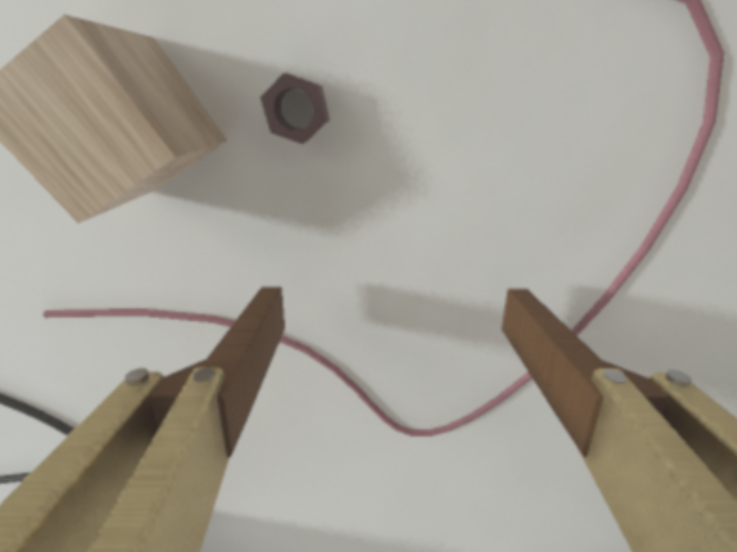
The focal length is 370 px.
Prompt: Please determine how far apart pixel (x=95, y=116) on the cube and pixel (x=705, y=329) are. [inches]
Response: About 9.5 inches

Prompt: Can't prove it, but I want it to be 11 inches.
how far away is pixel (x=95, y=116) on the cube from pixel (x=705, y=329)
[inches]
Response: About 9.5 inches

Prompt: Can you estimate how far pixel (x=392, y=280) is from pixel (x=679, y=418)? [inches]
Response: About 3.9 inches

